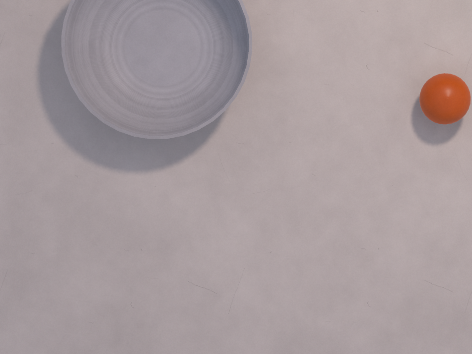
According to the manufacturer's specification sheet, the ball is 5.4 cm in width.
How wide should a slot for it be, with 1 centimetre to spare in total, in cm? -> 6.4 centimetres
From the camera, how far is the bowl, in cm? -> 134.4 centimetres
